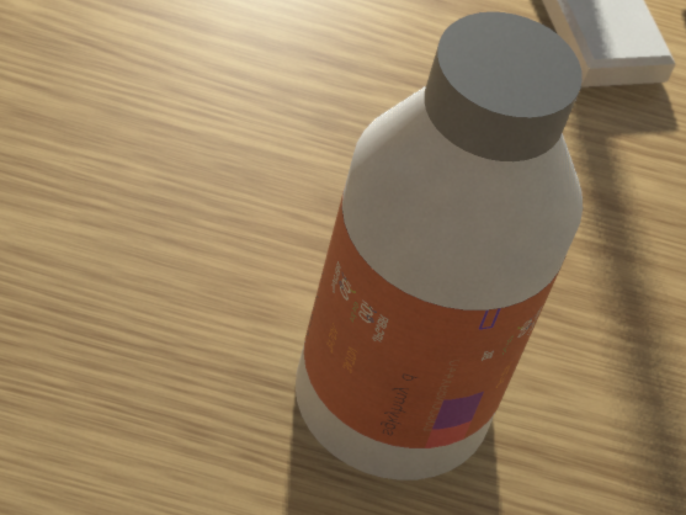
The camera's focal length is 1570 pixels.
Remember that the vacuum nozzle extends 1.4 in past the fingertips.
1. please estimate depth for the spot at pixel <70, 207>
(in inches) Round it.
It's about 17 in away.
